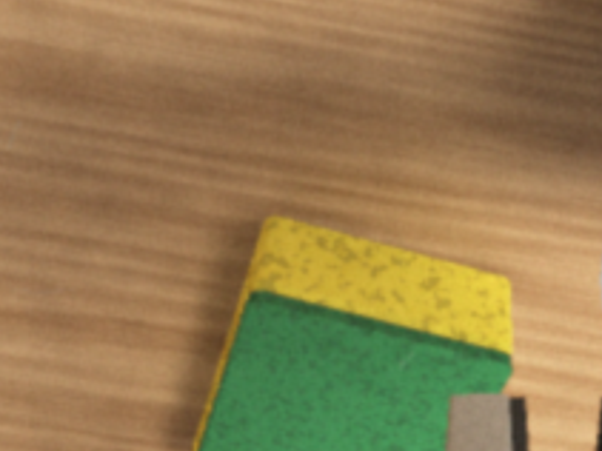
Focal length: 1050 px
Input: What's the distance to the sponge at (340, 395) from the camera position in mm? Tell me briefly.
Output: About 264 mm.
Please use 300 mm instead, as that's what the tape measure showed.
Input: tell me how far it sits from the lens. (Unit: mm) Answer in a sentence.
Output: It's 300 mm away.
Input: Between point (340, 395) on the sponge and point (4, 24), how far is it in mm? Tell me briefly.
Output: Straight line: 133 mm.
